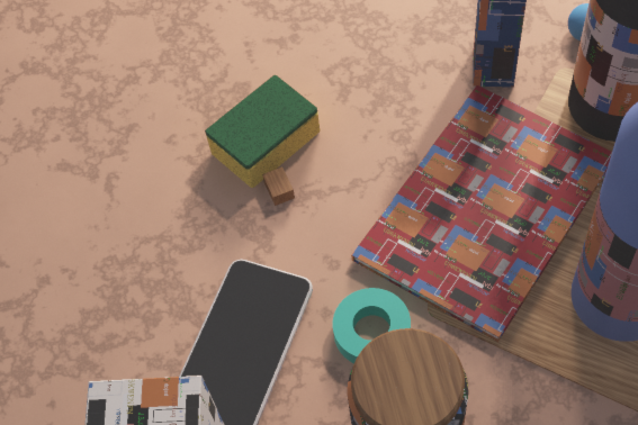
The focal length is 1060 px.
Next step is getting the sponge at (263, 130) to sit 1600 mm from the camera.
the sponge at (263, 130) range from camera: 973 mm
